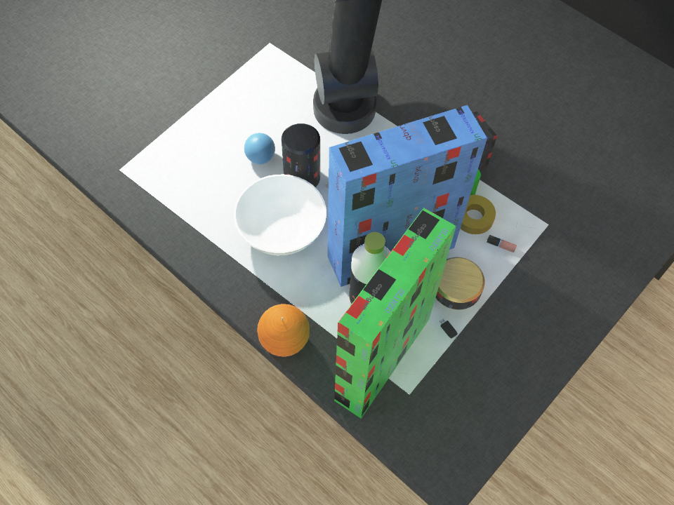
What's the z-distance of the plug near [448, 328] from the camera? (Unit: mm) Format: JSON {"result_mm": 1301}
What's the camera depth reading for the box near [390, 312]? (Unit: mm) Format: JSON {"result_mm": 989}
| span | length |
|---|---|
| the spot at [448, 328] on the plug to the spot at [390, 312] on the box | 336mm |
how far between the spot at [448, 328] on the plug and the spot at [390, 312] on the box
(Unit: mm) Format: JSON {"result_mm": 336}
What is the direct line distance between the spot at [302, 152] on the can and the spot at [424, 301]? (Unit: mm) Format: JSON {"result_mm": 345}
